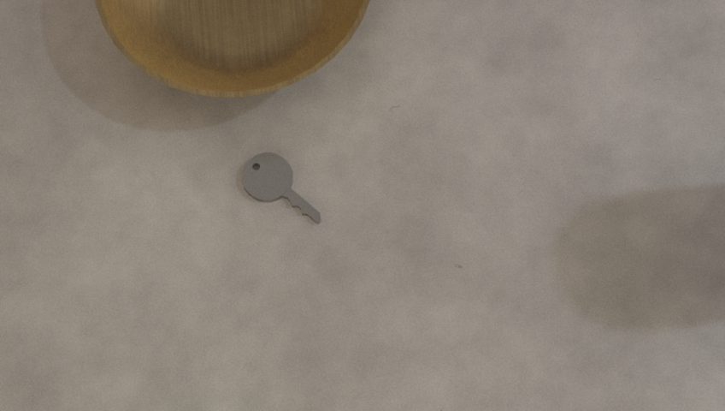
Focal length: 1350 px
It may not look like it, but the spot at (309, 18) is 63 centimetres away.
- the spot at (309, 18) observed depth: 63 centimetres
